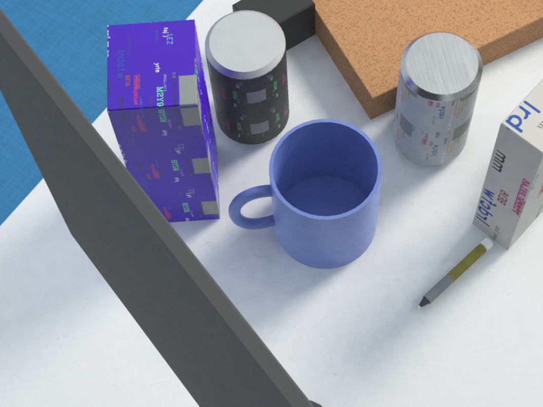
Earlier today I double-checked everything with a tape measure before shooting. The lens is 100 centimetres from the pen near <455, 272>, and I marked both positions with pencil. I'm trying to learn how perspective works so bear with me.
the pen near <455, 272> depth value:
100 centimetres
